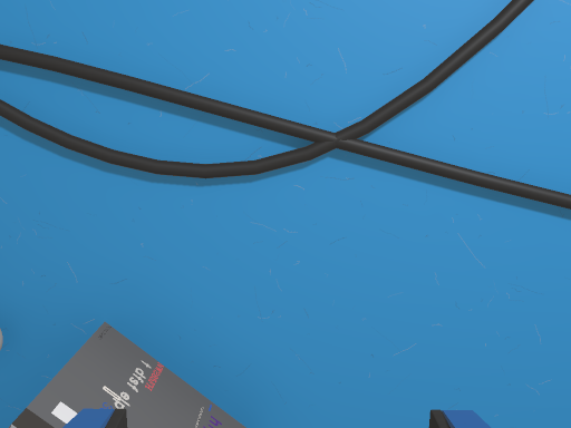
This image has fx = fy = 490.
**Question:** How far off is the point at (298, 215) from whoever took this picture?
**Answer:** Depth: 21.6 cm.

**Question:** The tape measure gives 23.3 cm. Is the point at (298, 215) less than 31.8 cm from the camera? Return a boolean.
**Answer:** True

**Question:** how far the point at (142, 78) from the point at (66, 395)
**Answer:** Straight line: 13.7 cm.

